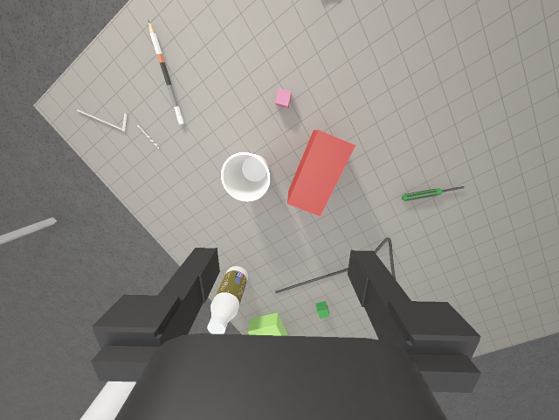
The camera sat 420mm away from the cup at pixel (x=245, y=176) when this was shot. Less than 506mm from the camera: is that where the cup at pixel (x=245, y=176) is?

Yes.

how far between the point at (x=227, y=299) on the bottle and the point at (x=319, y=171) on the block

Approximately 300mm.

